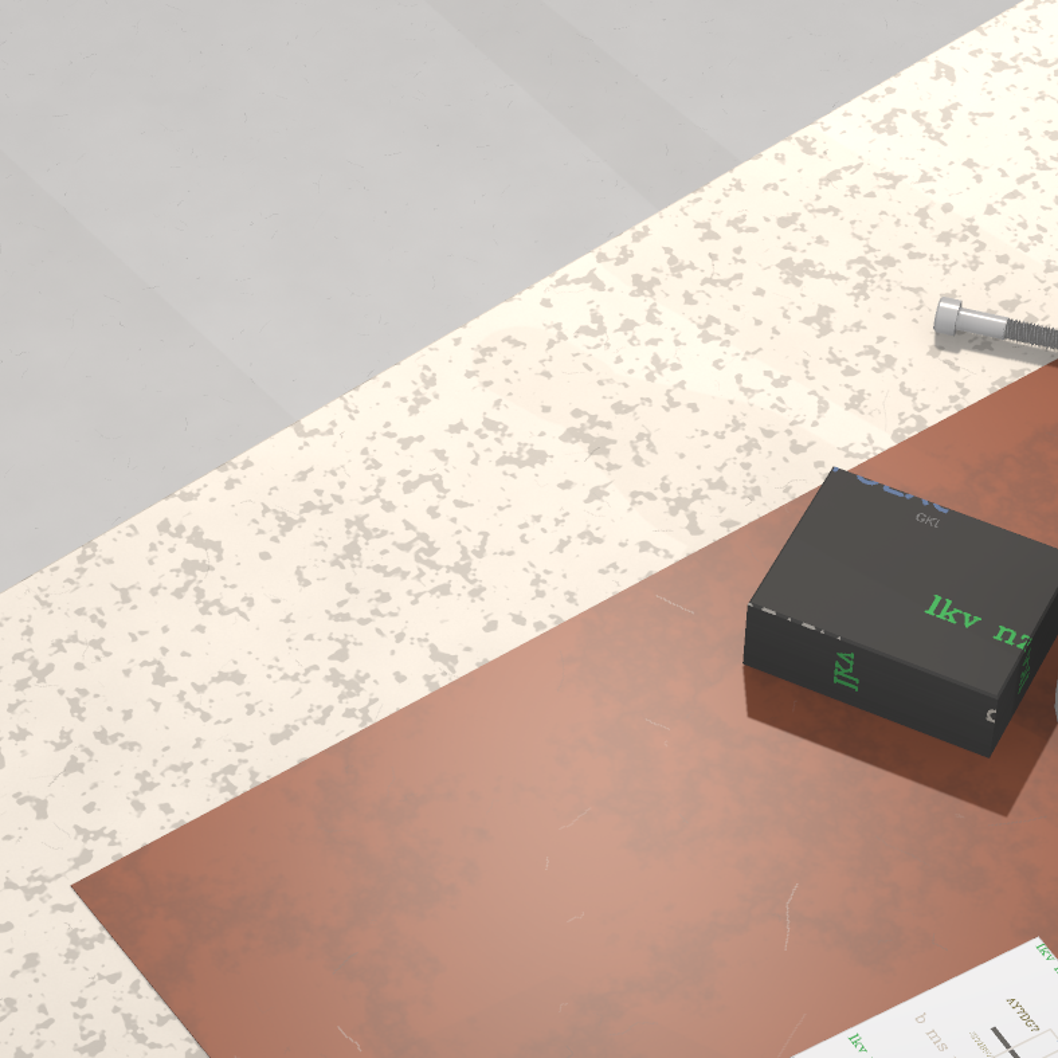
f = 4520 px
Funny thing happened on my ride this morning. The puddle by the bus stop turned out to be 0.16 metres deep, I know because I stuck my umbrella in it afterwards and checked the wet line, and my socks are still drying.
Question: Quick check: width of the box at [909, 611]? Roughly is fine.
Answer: 0.1 metres.

